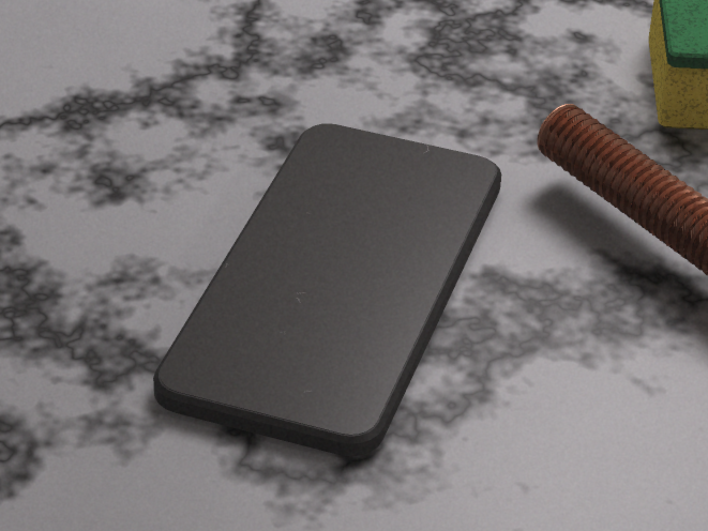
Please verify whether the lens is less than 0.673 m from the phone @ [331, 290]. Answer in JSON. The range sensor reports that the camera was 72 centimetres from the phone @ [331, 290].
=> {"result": false}
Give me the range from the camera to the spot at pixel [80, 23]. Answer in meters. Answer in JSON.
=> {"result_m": 0.864}
